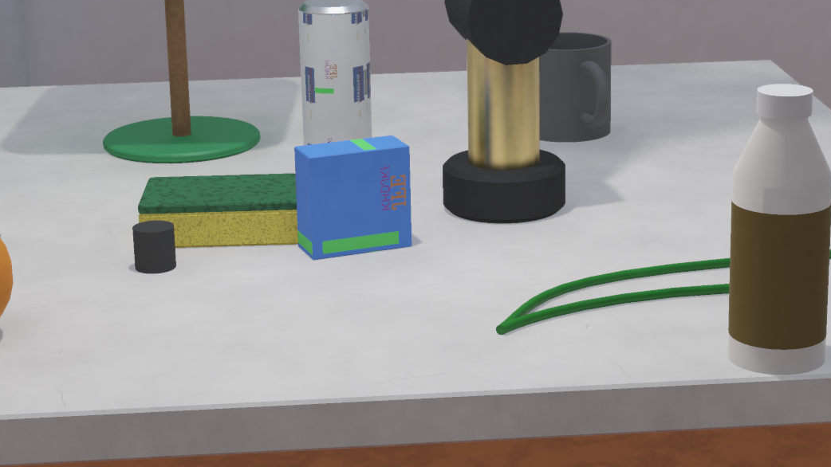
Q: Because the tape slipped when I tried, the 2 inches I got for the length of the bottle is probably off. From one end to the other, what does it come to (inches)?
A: 6.3 inches
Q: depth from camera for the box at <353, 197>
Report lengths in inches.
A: 49.4 inches
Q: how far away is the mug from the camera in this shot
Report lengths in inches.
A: 60.2 inches
